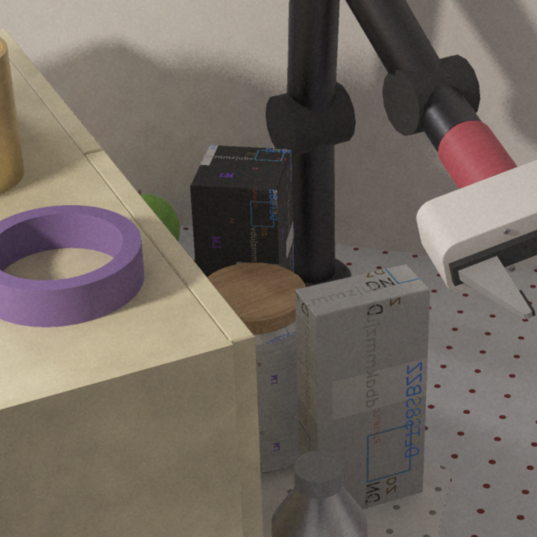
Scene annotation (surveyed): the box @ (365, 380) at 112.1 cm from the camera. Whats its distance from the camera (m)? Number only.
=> 1.121
